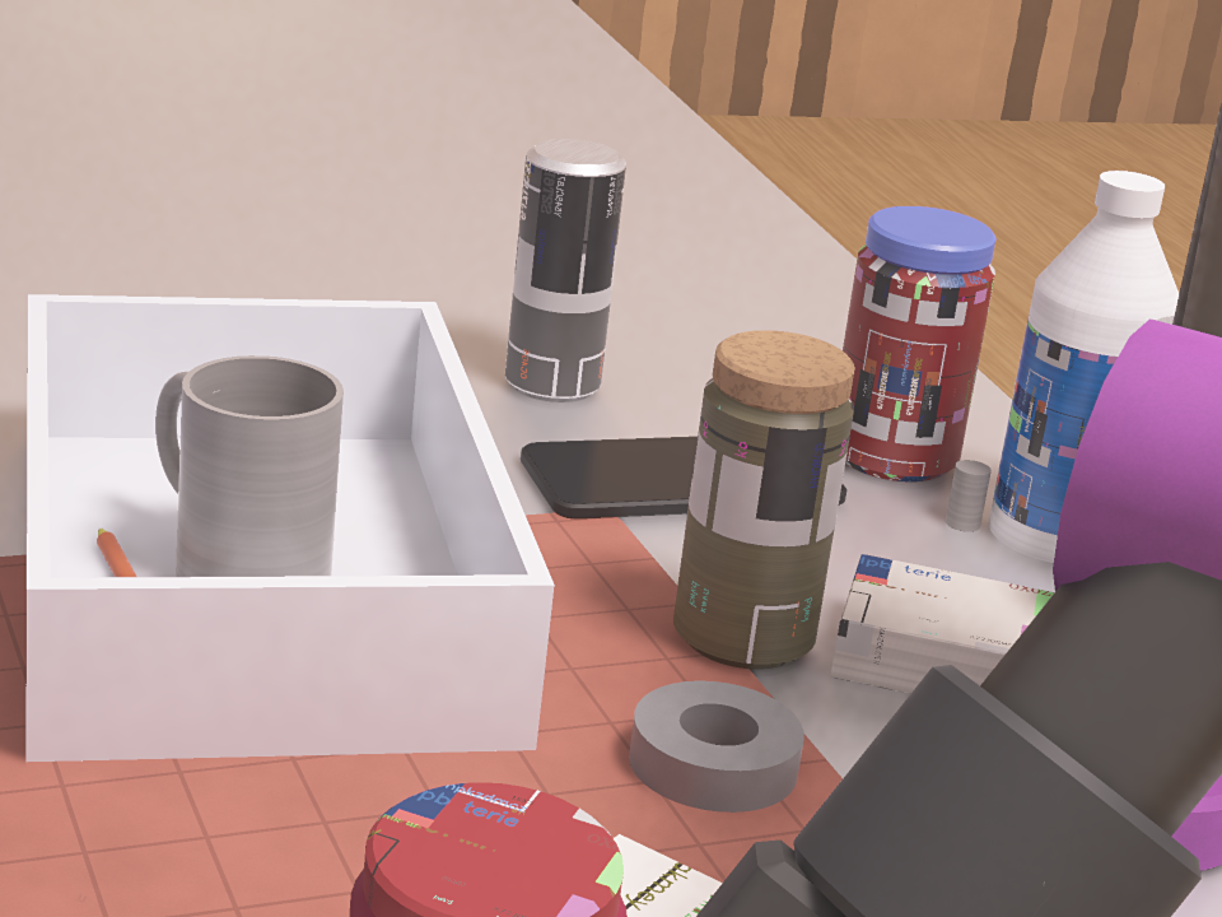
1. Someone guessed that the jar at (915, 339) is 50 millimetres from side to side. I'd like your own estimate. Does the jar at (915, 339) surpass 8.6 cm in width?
No.
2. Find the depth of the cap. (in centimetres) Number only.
115.4
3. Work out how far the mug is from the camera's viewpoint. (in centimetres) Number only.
98.3
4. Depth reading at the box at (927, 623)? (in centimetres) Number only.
100.6
